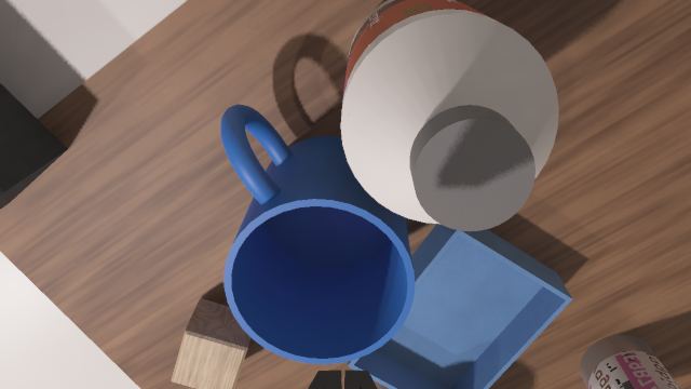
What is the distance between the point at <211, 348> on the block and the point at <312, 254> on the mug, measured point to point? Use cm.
About 7.3 cm.
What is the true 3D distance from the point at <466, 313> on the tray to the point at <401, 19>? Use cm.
Estimated: 19.6 cm.
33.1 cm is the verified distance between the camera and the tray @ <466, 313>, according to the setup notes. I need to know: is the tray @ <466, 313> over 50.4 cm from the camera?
No
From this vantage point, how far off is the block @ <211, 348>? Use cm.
That's 30.8 cm.
